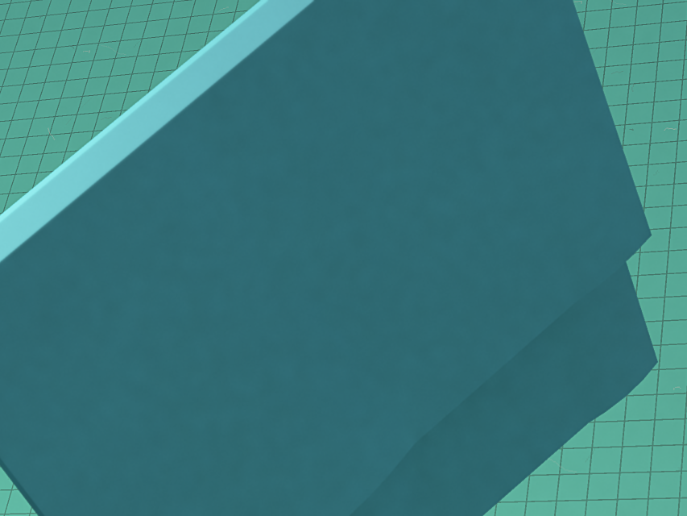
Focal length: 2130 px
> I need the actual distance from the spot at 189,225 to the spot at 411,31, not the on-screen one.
Approx. 2.8 inches
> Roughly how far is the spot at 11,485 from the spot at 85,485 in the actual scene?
Approx. 16.7 inches
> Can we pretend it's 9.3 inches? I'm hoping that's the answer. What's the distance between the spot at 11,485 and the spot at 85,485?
Approx. 16.7 inches
